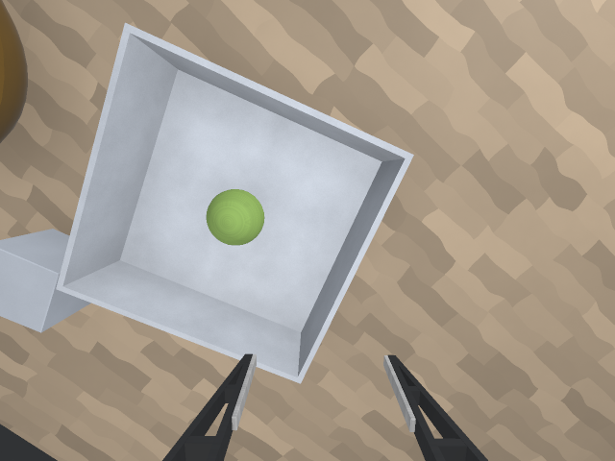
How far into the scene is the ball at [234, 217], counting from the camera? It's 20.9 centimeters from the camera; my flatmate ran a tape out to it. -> 20.9 centimeters
